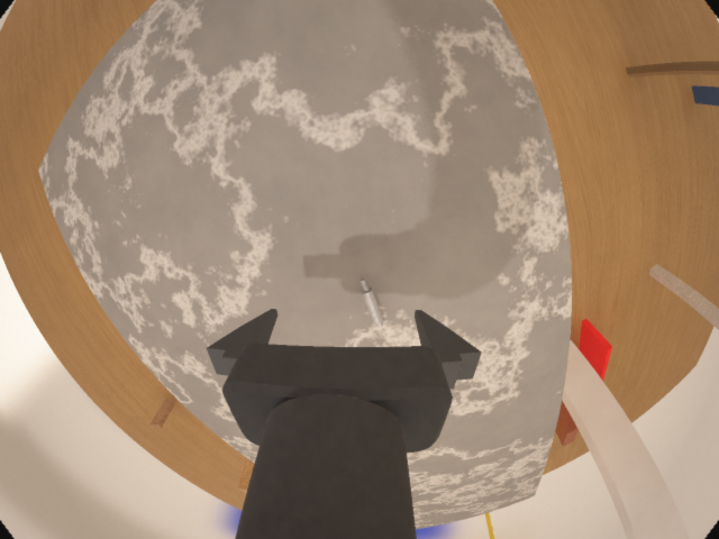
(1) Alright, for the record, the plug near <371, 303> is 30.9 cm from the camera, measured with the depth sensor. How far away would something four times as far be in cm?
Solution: 123.6 cm
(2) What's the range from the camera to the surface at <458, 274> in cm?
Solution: About 30.5 cm
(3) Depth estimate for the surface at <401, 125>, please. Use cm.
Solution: About 23.8 cm
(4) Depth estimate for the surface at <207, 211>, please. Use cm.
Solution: About 27.9 cm
